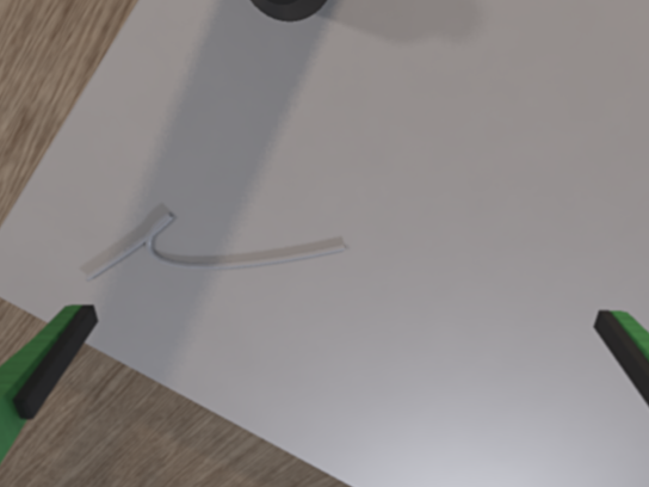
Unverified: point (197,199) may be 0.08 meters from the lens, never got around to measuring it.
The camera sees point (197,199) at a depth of 0.451 meters.
